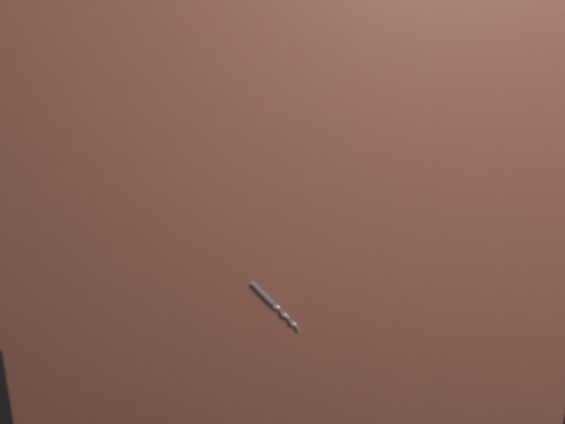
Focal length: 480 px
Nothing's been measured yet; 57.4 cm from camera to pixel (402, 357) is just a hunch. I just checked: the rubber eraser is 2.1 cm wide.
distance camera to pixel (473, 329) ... 41.1 cm
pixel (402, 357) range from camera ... 41.8 cm
